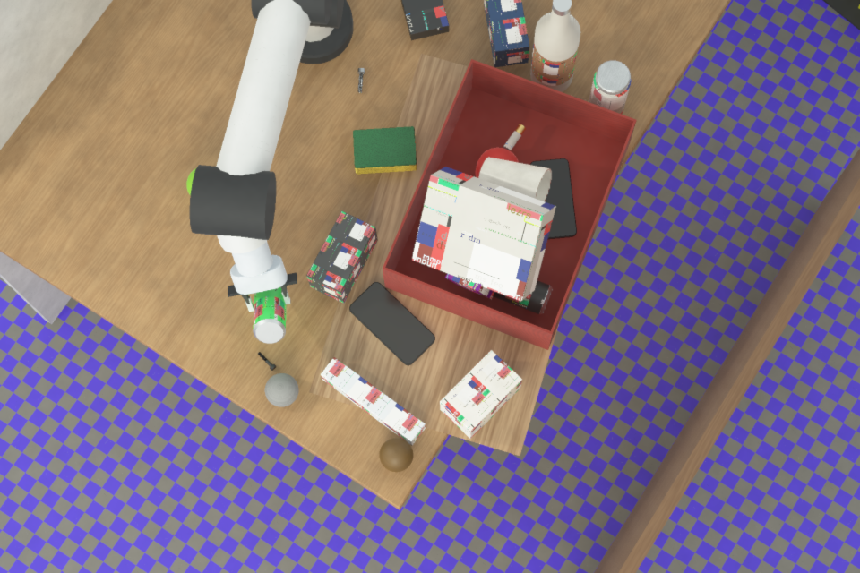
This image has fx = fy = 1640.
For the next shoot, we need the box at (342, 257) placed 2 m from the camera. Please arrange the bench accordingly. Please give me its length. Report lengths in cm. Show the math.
Depth ≈ 277.3 cm
Endpoints: (323, 292), (362, 220)
Span in the image = √((362 − 323)² + (292 − 220)²) = 82 px
Physical span = depth × span in the image ÷ focal length = 277.3 × 82 ÷ 1640 = 13.9 cm
